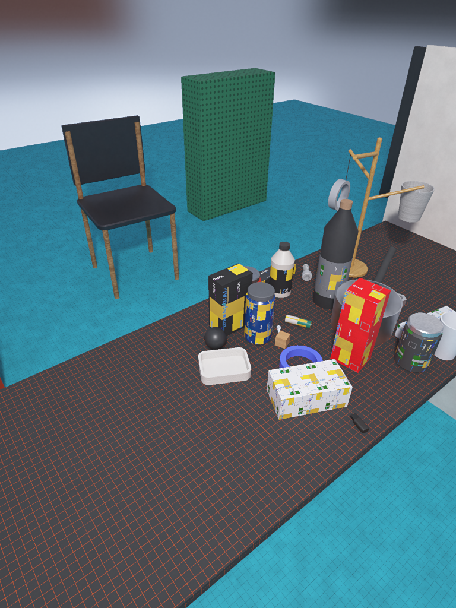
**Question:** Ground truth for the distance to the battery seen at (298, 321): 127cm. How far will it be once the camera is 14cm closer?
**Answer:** 113cm

